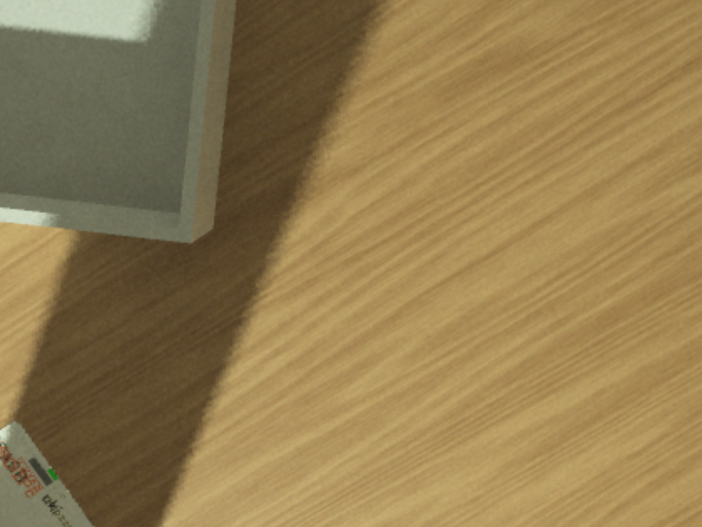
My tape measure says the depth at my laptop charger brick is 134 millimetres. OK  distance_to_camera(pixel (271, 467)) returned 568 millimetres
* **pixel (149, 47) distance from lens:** 531 millimetres
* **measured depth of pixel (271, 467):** 568 millimetres
